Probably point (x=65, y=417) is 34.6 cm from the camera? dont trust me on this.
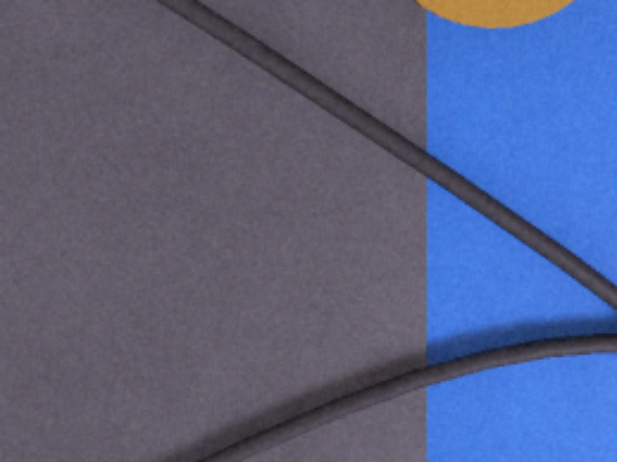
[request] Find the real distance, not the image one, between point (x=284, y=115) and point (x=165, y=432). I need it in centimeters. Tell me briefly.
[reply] Approximately 9.3 cm.
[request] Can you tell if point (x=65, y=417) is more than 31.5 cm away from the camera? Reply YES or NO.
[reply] NO
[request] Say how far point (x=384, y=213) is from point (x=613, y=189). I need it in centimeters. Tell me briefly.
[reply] About 5.9 cm, straight-line.
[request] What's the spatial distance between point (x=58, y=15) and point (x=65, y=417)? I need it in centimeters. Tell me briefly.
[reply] Somewhere around 10.6 cm.
